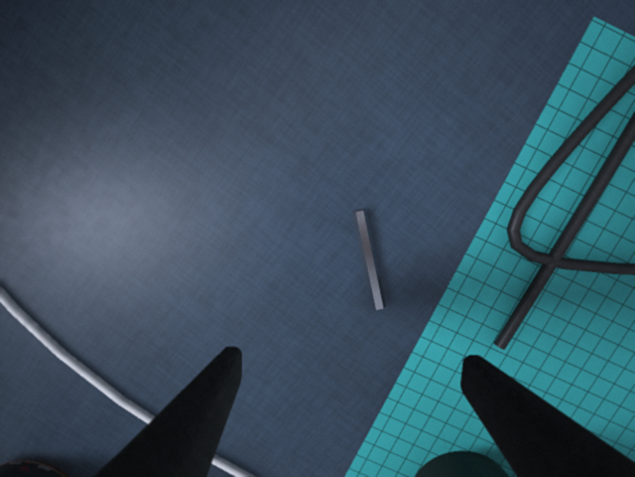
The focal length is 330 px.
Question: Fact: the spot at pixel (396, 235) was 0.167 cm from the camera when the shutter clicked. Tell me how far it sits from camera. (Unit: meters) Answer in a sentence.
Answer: It looks closer to 0.167 meters, so I'd double-check that 0.167 cm.

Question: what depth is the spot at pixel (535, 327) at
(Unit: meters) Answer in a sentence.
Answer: It's roughly 0.172 meters from the lens.

